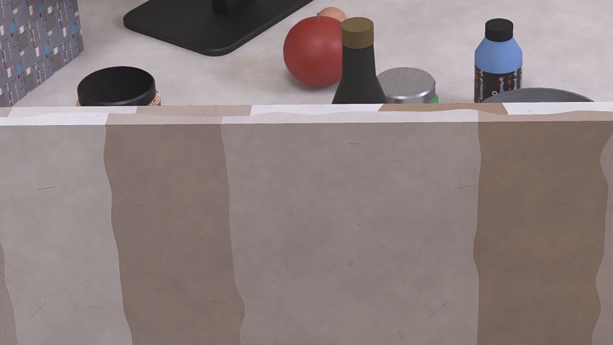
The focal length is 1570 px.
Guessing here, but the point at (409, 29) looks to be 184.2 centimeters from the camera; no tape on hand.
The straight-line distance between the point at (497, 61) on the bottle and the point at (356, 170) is 83.3 centimeters.
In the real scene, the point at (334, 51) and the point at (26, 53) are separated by 35.6 centimeters, point to point.
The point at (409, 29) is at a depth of 191.3 centimeters.
